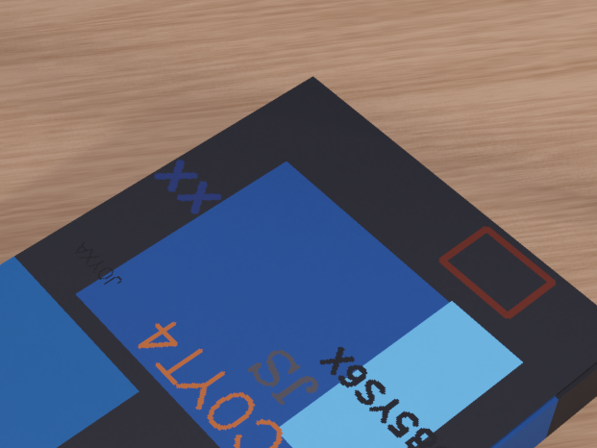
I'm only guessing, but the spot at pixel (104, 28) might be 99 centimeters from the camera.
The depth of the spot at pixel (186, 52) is 41.2 centimeters.
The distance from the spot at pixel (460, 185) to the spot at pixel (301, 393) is 9.6 centimeters.
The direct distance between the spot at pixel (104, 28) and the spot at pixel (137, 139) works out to 5 centimeters.
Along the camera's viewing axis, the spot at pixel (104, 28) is 41.8 centimeters out.
